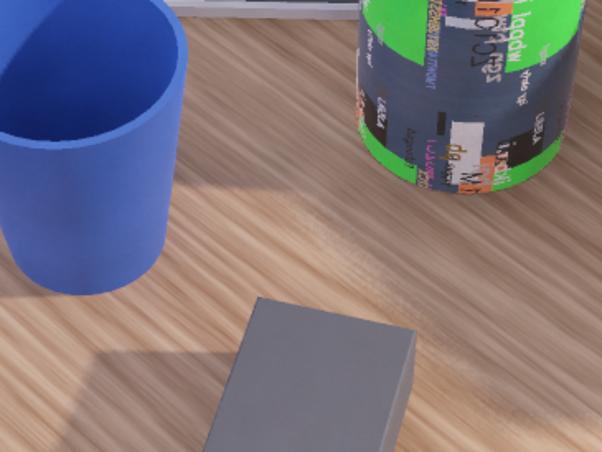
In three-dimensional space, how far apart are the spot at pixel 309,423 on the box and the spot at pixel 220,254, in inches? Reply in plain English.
I'd say 3.8 in.
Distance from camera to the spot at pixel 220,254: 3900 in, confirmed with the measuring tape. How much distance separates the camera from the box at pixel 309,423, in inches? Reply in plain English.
Roughly 22.6 in.
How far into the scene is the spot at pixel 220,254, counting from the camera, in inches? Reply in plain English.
About 25.8 in, going by the photo. Is 3900 in a typo?
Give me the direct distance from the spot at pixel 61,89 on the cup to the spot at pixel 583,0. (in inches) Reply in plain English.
Approximately 6.8 in.
